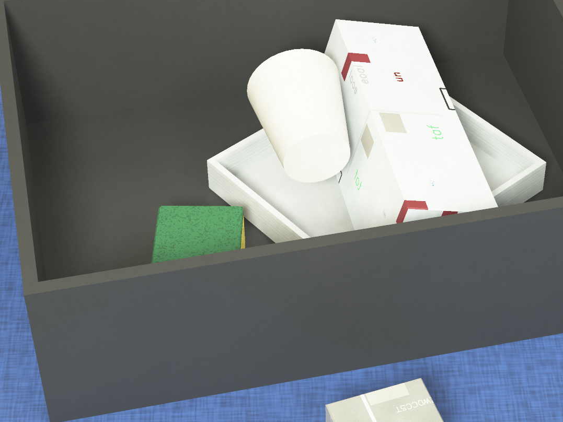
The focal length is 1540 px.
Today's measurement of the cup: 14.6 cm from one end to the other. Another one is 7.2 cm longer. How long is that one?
21.8 cm
